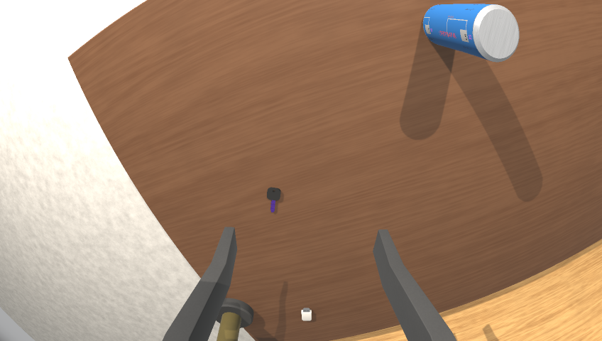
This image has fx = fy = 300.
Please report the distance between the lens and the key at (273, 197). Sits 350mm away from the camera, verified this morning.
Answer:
350mm.
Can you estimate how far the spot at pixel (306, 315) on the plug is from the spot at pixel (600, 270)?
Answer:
639mm.
